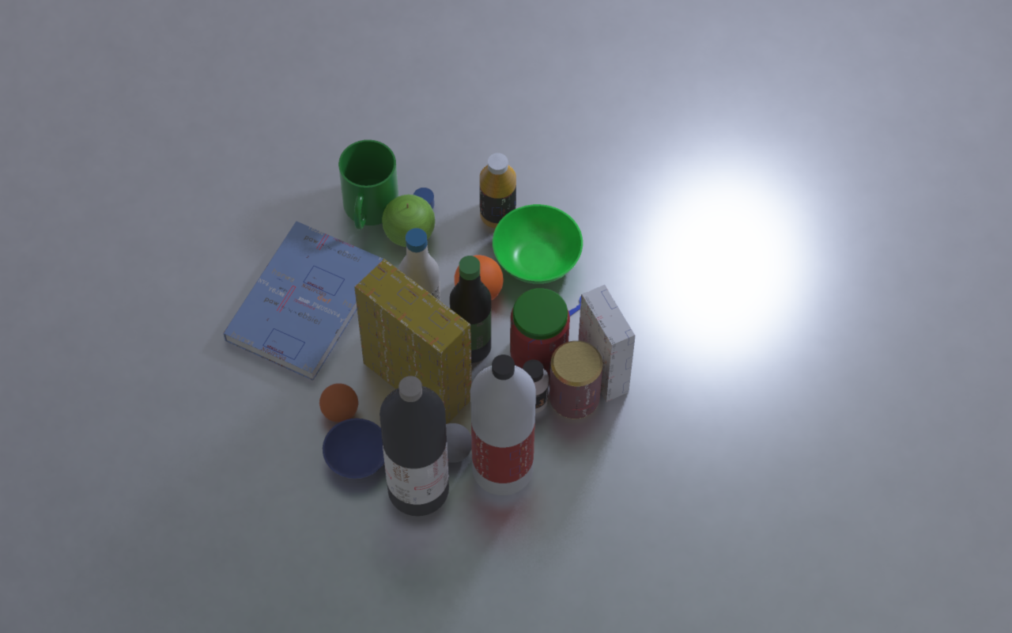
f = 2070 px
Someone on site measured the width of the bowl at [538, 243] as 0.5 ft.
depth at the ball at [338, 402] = 11 ft
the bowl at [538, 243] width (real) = 0.5 ft
